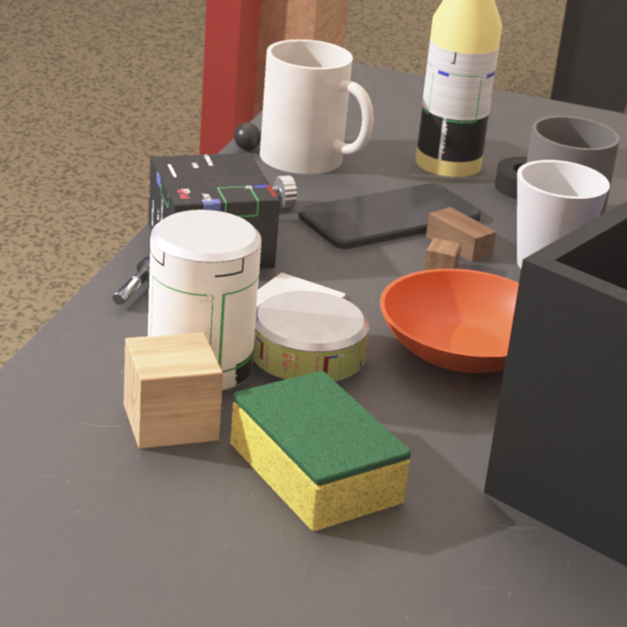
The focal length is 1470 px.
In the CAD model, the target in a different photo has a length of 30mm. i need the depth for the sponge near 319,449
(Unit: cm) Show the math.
Actual size: about 11.4 cm
Endpoints: (262, 385), (379, 510)
Size in pixels = sqrt((379 - 262)^2 + (510 - 385)^2) = 171 px
Distance = focal length * actual size / size in pixels = 1470 * 11.4 / 171 = 98.0 cm
